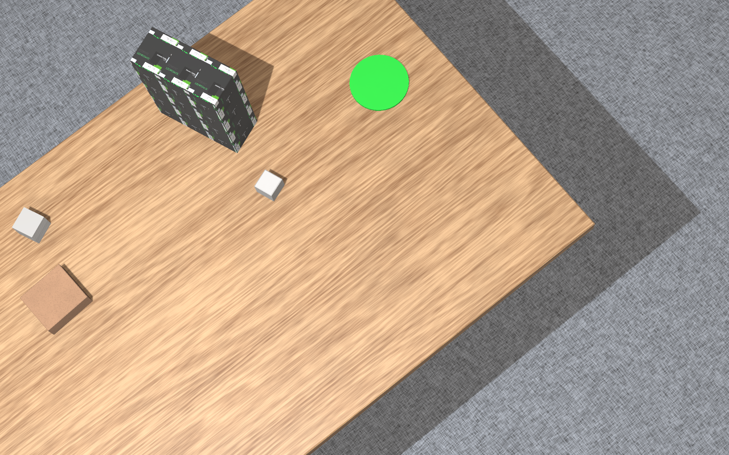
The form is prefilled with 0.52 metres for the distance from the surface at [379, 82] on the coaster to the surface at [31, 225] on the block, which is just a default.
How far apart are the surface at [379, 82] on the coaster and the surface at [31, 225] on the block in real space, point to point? approx. 0.6 metres
